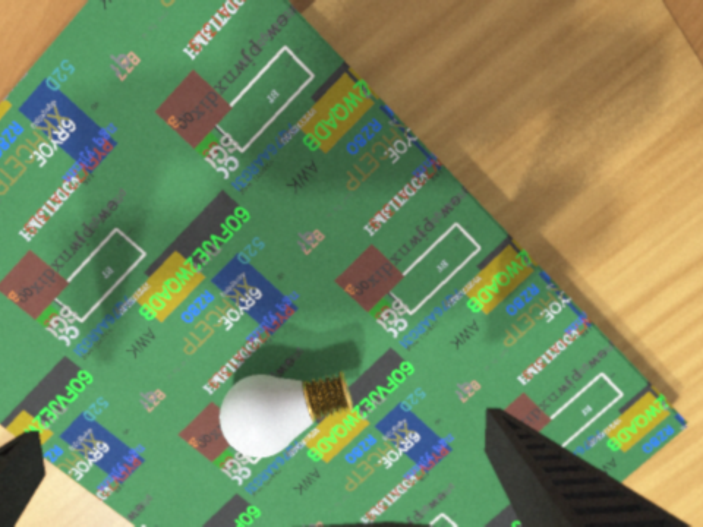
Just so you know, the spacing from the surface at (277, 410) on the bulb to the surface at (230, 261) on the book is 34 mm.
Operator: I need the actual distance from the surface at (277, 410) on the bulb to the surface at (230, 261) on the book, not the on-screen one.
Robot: 34 mm.
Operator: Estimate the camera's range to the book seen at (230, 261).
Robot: 135 mm.
